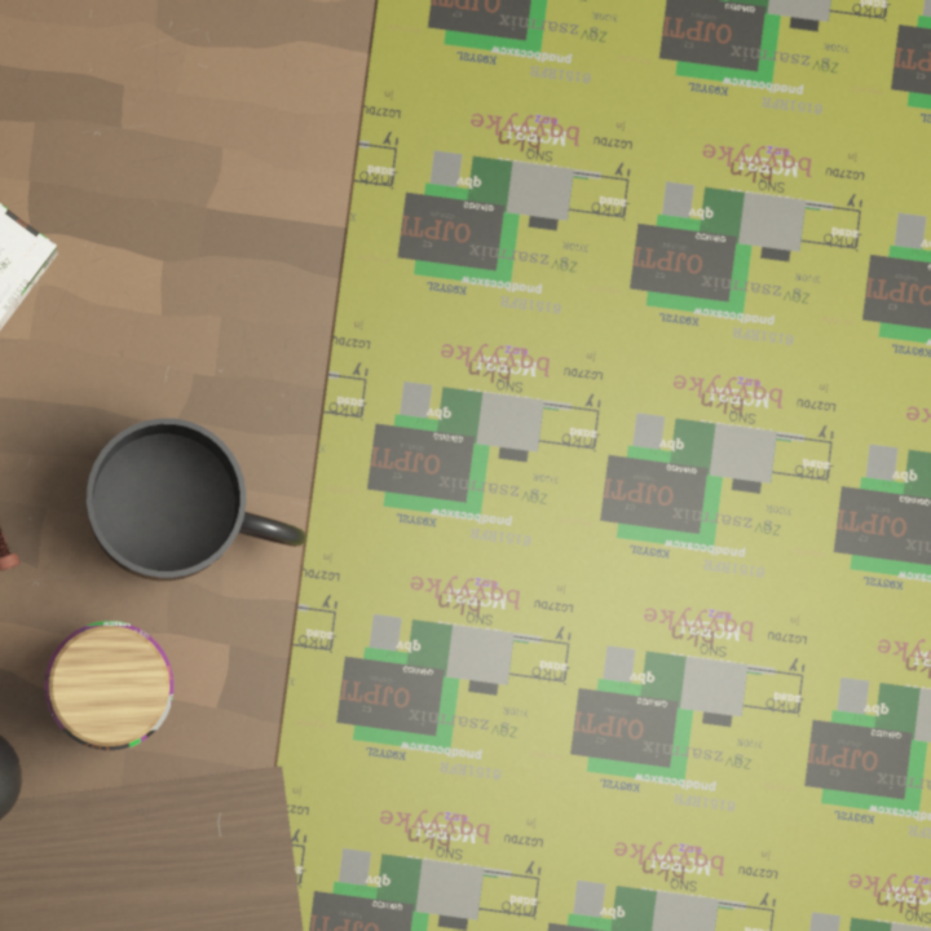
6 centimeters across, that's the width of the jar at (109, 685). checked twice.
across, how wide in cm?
6 centimeters
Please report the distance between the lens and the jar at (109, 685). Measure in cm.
169 centimeters
